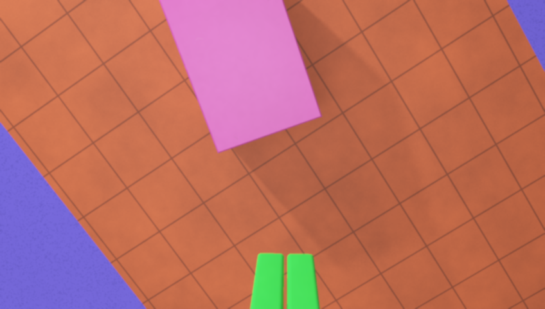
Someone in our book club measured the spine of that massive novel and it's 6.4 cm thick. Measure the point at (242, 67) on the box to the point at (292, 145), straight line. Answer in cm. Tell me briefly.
approx 8.6 cm
